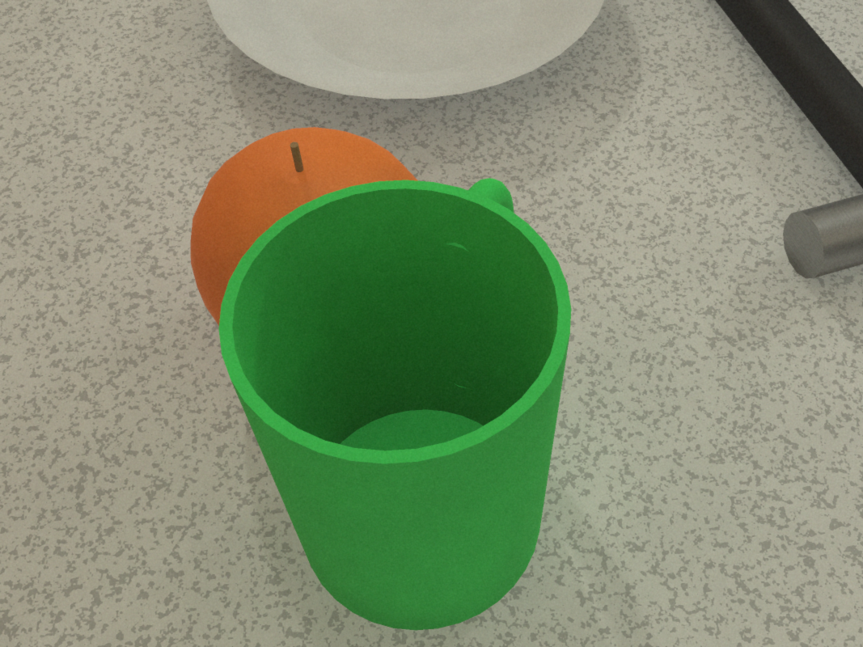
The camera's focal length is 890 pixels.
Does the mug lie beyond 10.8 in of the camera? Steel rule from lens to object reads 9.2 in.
no
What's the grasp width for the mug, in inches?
2.4
